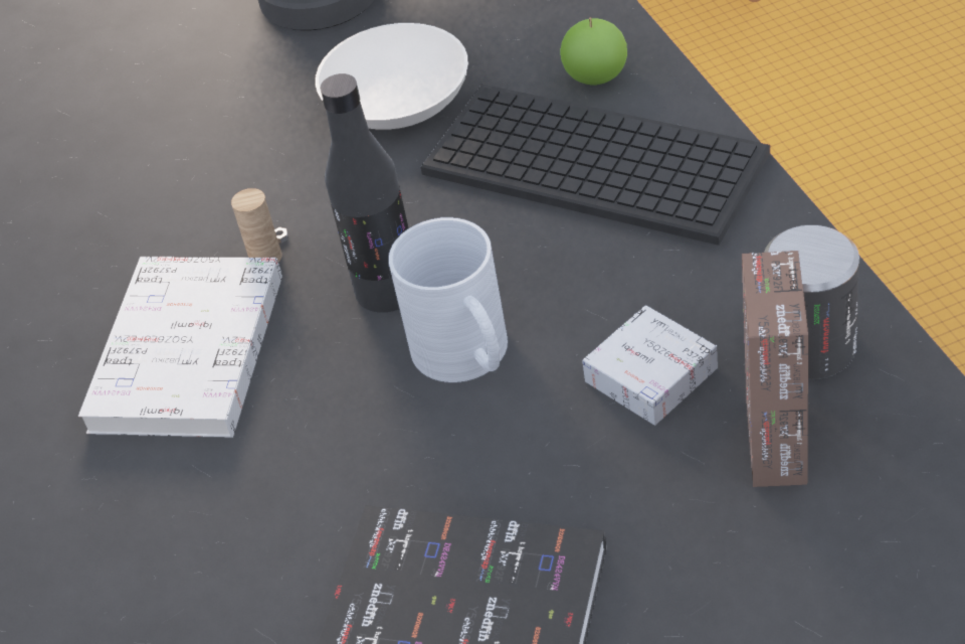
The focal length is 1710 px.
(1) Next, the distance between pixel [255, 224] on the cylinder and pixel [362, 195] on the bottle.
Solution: About 16cm.
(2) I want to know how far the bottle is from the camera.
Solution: About 141cm.
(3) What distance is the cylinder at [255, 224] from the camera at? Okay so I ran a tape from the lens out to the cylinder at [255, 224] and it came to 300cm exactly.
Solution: 300cm.
